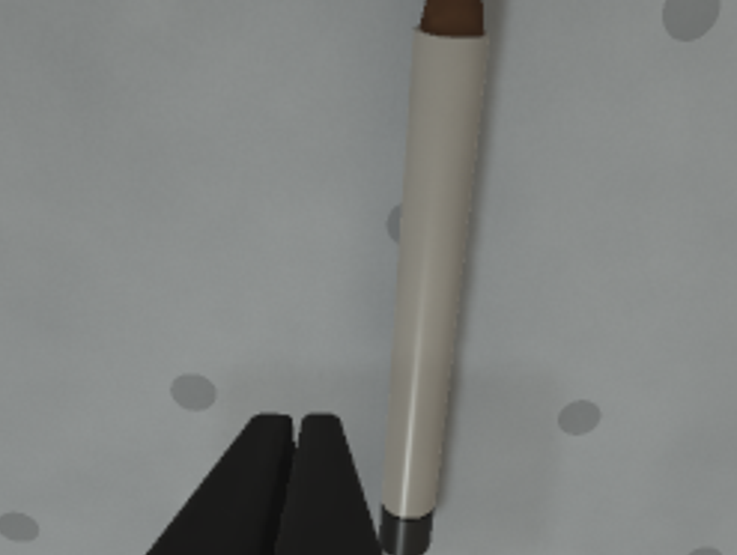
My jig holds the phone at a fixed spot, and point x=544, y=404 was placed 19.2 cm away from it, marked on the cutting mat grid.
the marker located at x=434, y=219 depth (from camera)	15.6 cm
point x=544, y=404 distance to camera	19.2 cm
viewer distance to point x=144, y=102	16.1 cm
